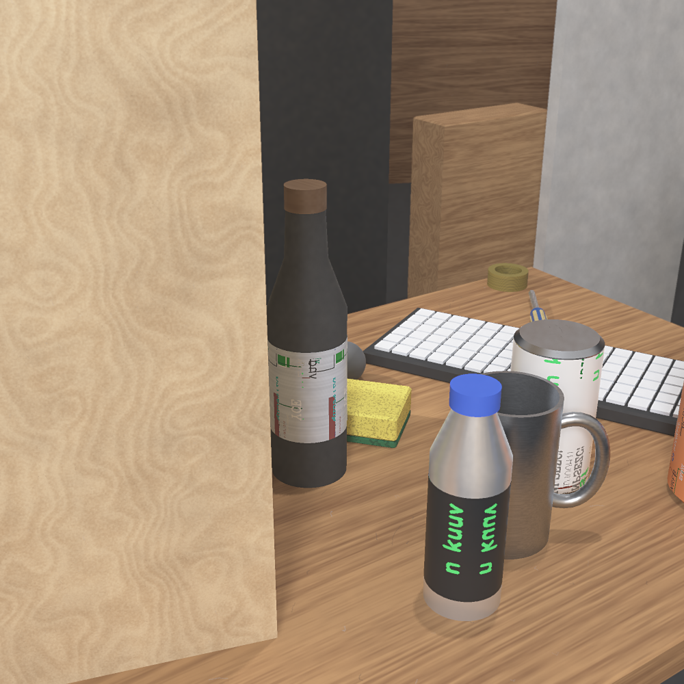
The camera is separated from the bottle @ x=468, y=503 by 55cm.
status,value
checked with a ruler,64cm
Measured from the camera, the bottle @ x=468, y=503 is 64cm away.
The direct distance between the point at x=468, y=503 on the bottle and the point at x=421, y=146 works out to 191cm.
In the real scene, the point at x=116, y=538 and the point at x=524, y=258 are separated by 221cm, point to point.
